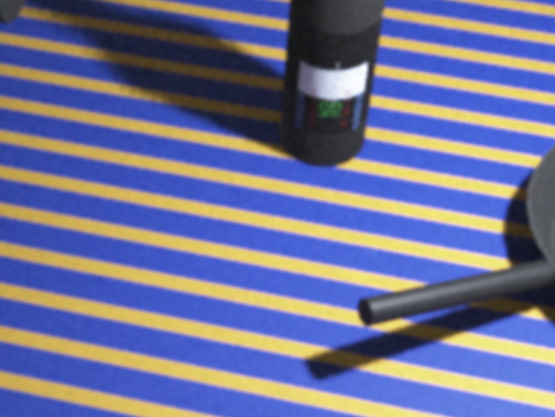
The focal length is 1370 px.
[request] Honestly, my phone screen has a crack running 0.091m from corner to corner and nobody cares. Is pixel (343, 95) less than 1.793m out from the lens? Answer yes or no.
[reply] yes
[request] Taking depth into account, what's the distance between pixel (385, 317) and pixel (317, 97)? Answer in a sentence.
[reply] I get 0.223m.
